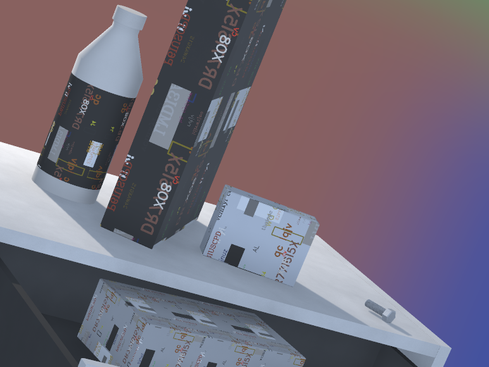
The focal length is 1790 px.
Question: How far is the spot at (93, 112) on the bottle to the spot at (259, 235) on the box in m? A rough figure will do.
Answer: The vector from the spot at (93, 112) on the bottle to the spot at (259, 235) on the box has a length of 0.2 meters.

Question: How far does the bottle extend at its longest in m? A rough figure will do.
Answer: Along its longest axis, the bottle measures 0.2 meters.

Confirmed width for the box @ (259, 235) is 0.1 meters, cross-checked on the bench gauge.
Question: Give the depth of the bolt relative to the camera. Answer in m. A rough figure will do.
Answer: The camera depth at the bolt is 1.8 meters.

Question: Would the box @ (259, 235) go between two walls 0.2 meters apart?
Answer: yes

